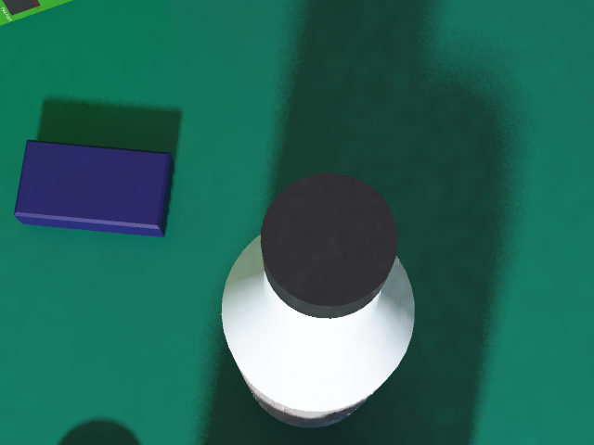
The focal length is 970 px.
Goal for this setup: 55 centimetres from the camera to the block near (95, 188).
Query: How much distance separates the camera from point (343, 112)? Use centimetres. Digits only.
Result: 47
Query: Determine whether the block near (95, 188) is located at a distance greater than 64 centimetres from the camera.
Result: Nope.
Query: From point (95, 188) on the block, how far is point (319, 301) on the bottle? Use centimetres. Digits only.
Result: 25
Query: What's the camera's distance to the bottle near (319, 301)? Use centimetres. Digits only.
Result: 21
